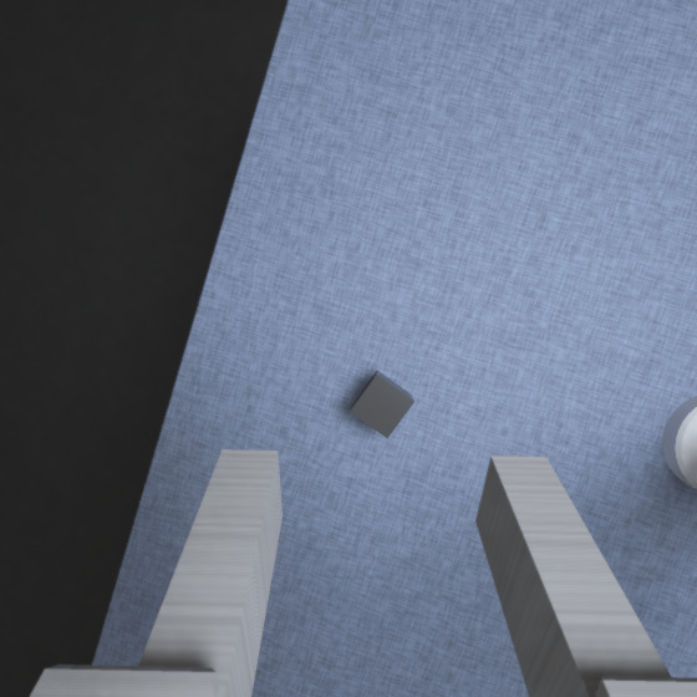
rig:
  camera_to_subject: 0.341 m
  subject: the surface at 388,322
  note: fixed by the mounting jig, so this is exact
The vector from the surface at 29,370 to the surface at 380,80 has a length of 1.227 m.
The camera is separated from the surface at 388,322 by 0.341 m.
